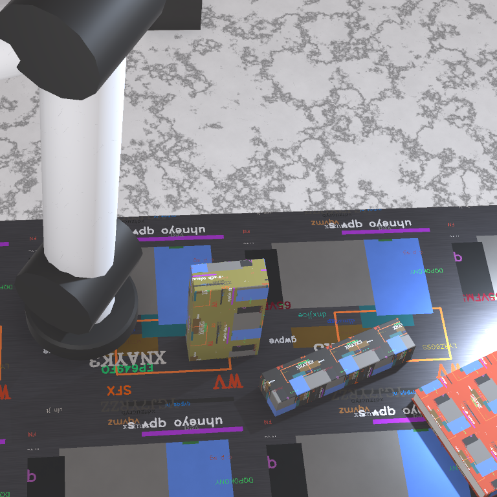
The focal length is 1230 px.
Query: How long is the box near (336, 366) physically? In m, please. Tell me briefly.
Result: Maybe 0.2 m.
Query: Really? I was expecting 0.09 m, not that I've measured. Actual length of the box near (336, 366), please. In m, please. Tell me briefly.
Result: About 0.2 m.
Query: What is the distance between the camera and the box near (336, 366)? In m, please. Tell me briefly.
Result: Estimated at 1.55 m.
